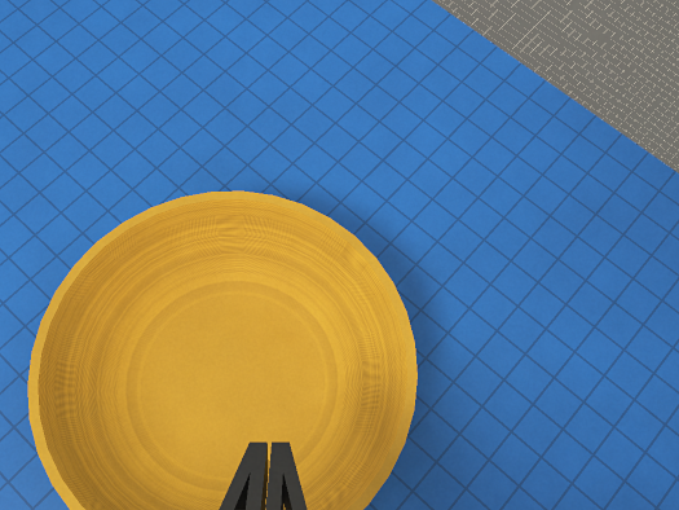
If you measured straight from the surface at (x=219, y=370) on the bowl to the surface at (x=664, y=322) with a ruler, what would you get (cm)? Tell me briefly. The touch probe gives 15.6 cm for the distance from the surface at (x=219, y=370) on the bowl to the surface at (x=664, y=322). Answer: 15.6 cm, going by the figure you gave.
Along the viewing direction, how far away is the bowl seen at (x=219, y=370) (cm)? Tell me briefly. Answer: 23.1 cm from the camera.
